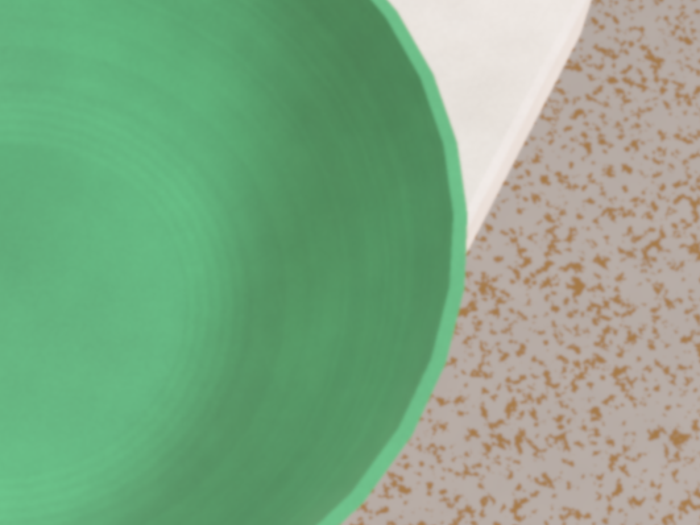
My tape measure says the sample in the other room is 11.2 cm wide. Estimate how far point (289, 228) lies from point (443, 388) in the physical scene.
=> 95.5 cm
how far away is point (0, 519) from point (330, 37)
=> 12.6 cm
